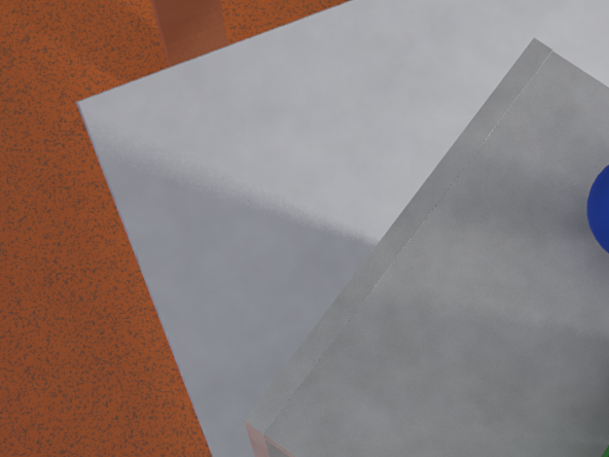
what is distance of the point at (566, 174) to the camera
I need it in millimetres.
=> The depth is 1108 mm.
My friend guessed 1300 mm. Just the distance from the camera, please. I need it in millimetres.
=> I'd say 1108 mm.
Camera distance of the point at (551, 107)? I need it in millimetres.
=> 1122 mm, roughly.
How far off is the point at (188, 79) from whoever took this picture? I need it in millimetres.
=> Depth: 1725 mm.
